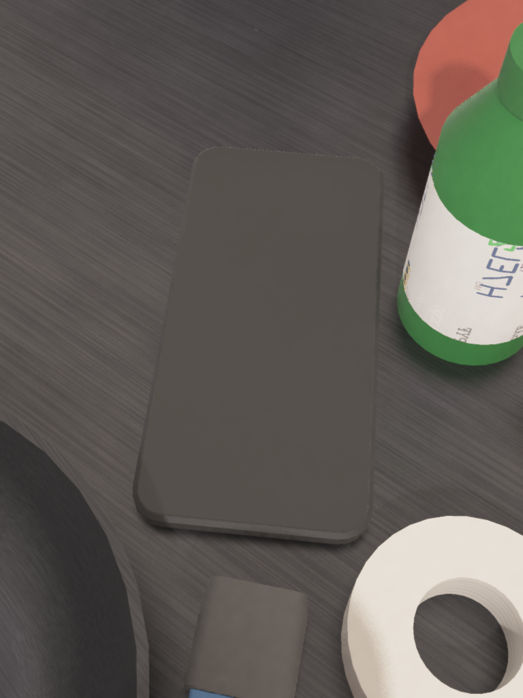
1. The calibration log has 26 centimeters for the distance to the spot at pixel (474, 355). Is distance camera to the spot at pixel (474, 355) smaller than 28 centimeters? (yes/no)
yes
